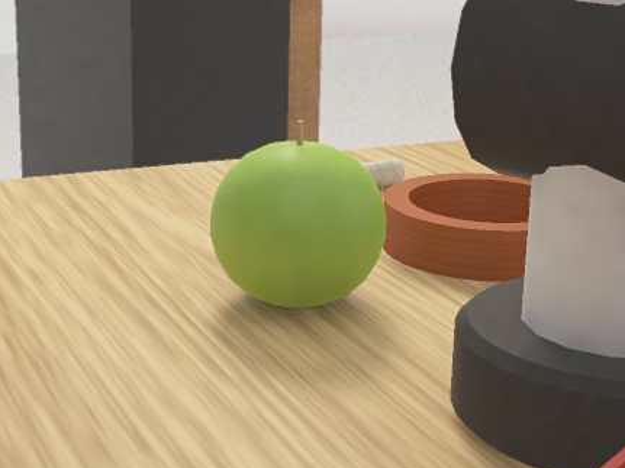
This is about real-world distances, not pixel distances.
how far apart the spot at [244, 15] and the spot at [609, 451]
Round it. Around 1.16 metres
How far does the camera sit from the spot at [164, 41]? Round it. Around 1.47 metres
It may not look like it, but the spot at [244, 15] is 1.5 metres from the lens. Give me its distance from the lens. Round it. 1.5 metres
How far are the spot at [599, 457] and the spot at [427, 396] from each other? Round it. Around 0.08 metres
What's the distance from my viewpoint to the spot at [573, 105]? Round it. Around 0.39 metres
